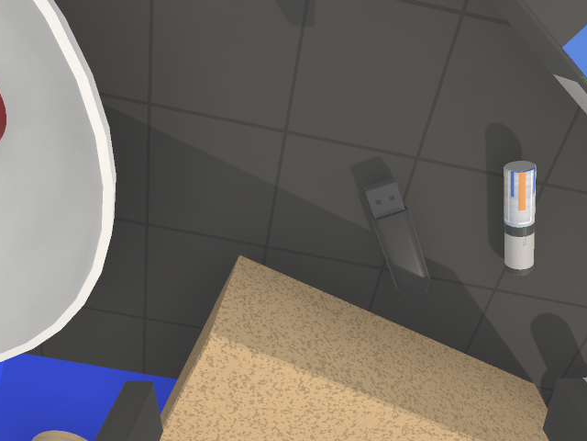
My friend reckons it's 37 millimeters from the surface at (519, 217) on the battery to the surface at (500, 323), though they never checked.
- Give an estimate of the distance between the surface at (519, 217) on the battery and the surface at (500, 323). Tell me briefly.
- Straight line: 59 millimeters.
